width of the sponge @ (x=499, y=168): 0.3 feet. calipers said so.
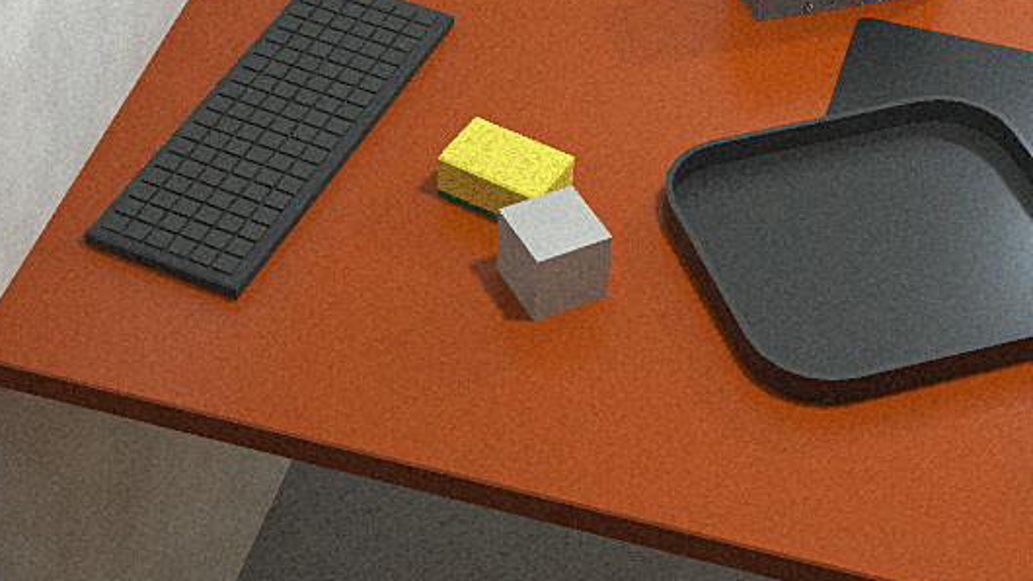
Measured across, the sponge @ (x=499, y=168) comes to 0.3 feet.
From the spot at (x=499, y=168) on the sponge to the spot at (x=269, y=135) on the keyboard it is 0.7 feet.
